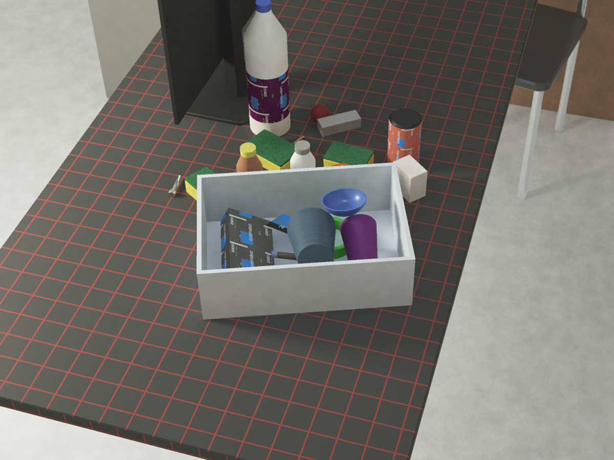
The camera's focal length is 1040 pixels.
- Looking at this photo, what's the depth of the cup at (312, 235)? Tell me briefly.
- Approximately 1.86 meters.
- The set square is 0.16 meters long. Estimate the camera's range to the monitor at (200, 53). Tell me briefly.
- 2.15 meters or so.
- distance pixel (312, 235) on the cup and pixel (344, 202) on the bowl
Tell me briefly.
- It comes to 0.15 meters.
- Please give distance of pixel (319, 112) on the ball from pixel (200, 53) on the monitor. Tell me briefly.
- Around 0.29 meters, point to point.
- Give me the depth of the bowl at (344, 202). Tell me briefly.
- 1.98 meters from the camera.
